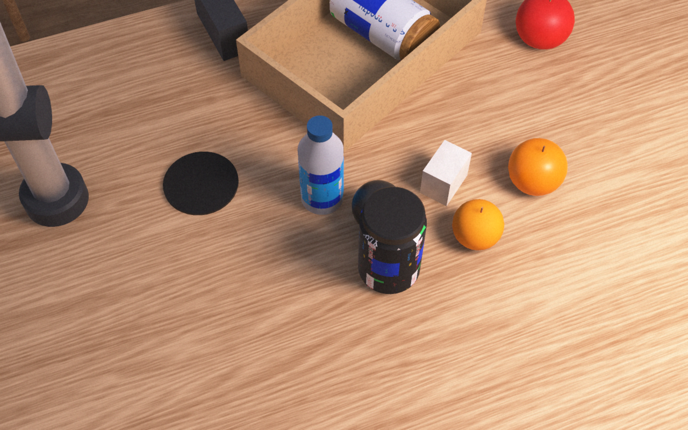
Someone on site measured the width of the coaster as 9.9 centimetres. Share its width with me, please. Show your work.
True size ≈ 9.9 cm (as stated)
No estimate is needed, so the answer is 9.9 cm.
